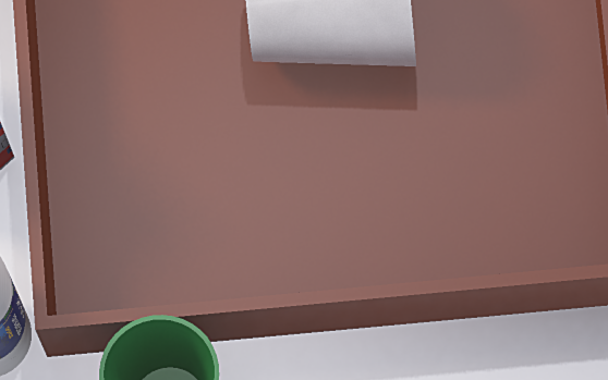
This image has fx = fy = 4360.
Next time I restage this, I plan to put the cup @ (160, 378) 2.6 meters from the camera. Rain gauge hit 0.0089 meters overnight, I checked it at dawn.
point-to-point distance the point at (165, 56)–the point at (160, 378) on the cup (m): 0.2
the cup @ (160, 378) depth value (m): 2.9
